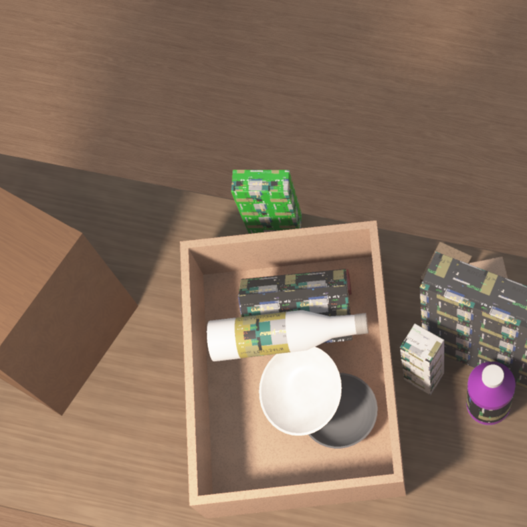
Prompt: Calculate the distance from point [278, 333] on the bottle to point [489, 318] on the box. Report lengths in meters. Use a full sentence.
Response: A string stretched from point [278, 333] on the bottle to point [489, 318] on the box would measure 0.32 m.

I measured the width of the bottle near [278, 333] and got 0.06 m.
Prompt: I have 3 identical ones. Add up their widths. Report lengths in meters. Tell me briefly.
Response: That comes to 0.18 m.

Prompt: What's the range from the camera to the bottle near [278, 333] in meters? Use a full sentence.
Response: The bottle near [278, 333] has a depth from the camera of 1.73 m.

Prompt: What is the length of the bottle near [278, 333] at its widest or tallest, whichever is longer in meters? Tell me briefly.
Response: Along its longest axis, the bottle near [278, 333] measures 0.24 m.

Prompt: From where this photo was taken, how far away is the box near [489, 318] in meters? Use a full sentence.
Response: In camera coordinates, the box near [489, 318] has a depth of 1.61 m.

